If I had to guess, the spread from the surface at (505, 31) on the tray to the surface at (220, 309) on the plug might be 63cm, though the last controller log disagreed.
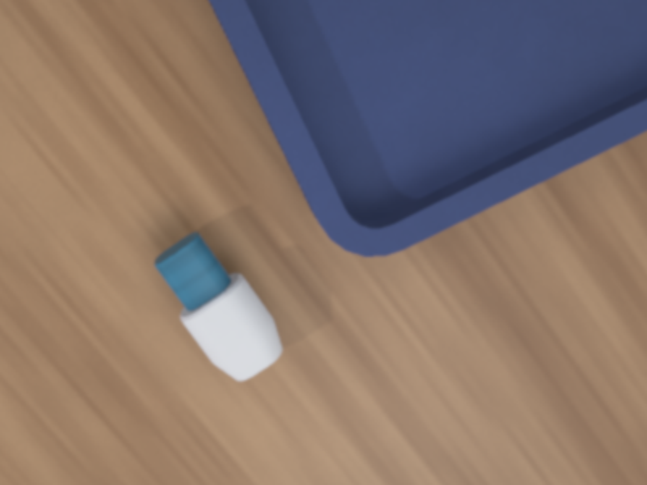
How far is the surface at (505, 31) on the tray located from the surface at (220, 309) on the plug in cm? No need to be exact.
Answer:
8
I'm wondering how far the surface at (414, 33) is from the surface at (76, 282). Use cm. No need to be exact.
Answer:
8
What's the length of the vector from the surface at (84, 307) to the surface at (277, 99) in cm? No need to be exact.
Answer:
6
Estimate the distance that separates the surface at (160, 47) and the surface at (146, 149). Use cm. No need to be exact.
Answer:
2
